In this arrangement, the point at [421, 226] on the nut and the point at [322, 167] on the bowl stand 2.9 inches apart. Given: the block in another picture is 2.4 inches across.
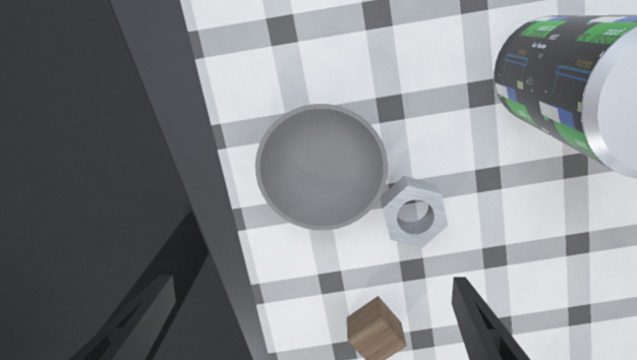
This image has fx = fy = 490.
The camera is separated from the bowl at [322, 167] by 12 inches.
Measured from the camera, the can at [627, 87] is 6.8 inches away.
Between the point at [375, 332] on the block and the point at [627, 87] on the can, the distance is 8.2 inches.
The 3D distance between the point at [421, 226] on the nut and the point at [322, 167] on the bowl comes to 2.9 inches.
